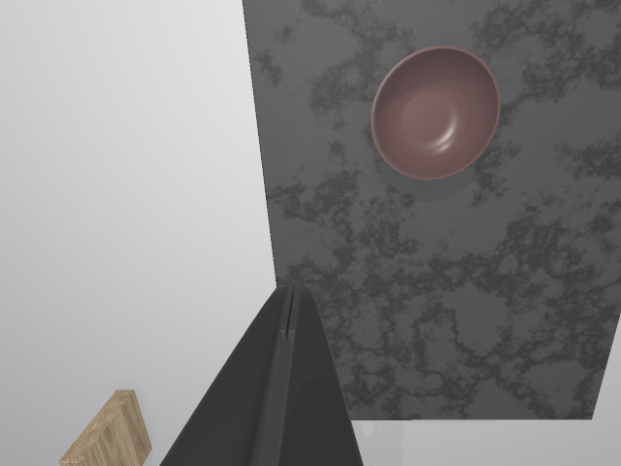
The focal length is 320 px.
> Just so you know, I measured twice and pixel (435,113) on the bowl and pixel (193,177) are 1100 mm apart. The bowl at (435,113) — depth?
423 mm.
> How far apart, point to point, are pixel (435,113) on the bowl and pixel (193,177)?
1100 mm.
